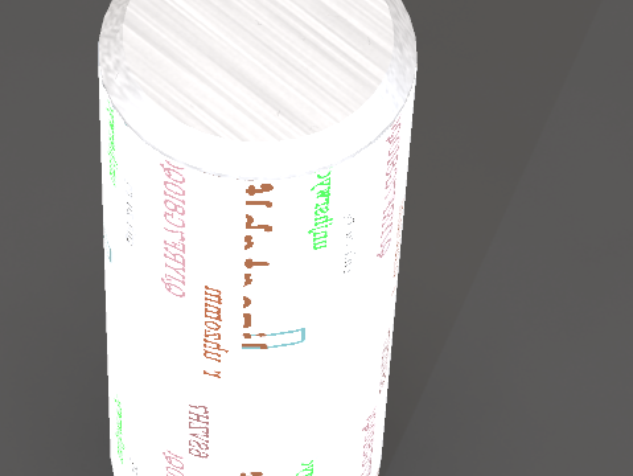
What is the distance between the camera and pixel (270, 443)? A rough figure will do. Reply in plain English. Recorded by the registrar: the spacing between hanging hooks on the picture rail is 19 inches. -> The distance from the camera to pixel (270, 443) is 24 inches.
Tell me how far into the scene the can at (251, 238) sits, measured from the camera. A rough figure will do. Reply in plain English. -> The depth of the can at (251, 238) is 22 inches.
